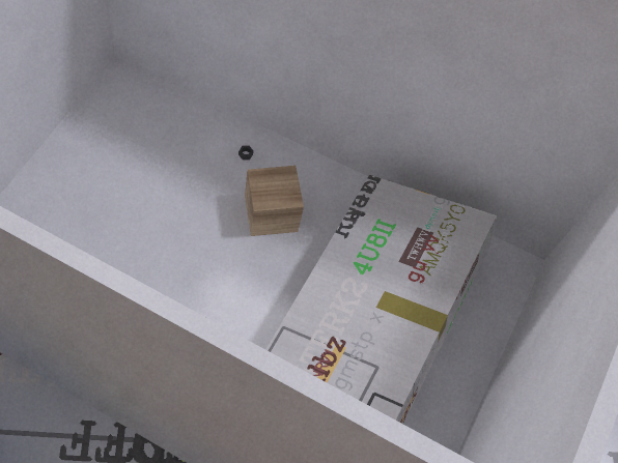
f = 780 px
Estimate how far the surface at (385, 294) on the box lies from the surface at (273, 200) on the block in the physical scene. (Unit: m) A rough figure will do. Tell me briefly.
Roughly 0.1 m.

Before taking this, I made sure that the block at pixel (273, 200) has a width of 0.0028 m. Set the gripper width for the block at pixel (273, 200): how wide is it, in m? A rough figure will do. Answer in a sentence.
That 0.0028 m doesn't fit this picture. I'd estimate 0.04 m.

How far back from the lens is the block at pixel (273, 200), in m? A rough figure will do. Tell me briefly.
Around 0.53 m.

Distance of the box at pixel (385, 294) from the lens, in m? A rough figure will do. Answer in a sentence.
The camera is 0.49 m from the box at pixel (385, 294).

